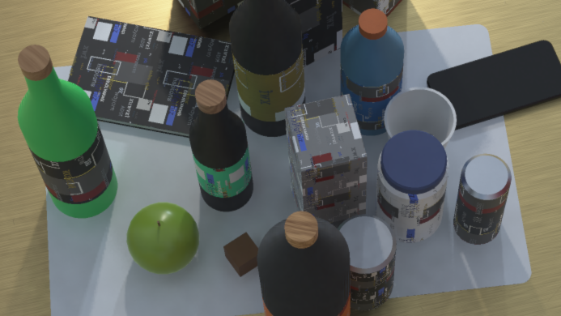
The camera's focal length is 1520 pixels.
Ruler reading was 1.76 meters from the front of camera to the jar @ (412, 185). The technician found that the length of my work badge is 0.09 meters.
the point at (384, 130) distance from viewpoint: 1.97 meters
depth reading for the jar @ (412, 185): 1.76 meters
